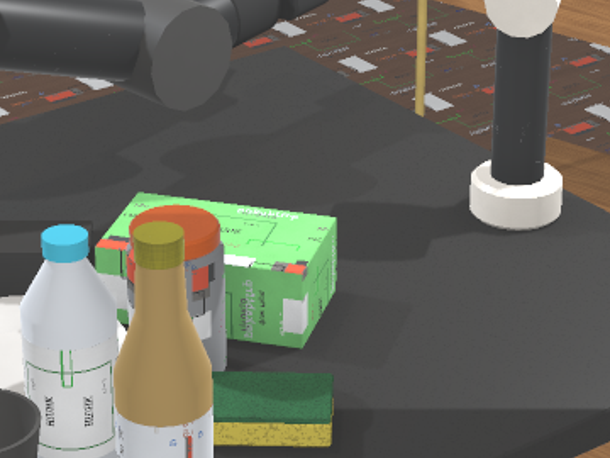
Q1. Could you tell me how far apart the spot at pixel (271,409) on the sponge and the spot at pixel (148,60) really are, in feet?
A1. 1.4 ft

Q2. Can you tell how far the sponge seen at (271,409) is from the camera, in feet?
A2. 5.1 ft

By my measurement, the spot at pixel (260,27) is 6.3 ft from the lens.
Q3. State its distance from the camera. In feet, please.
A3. 6.3 ft

